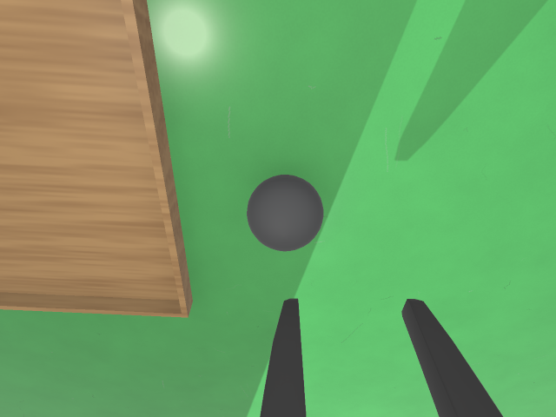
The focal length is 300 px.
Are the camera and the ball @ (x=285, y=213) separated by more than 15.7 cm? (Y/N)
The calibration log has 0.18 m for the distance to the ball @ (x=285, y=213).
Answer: Y
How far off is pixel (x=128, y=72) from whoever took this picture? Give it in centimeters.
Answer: 17.6 cm from the camera.
